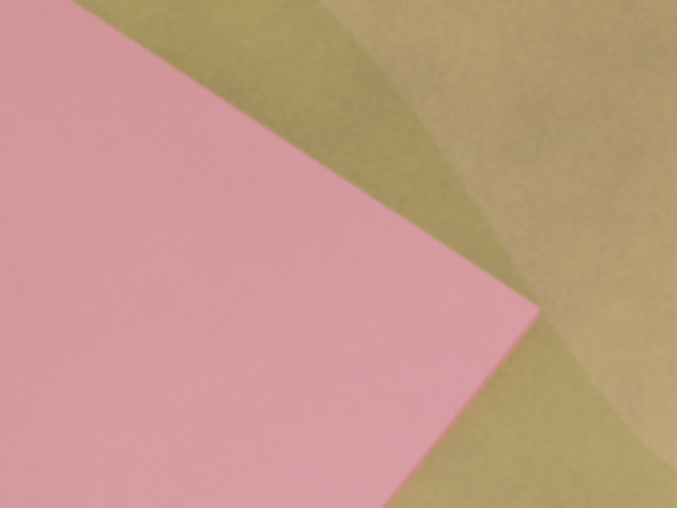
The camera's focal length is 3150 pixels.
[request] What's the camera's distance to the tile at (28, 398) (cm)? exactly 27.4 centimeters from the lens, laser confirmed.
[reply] 27.4 centimeters
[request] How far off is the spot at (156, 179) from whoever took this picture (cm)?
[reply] approx. 28.4 centimeters
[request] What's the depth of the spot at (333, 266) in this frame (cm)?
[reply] approx. 28.1 centimeters
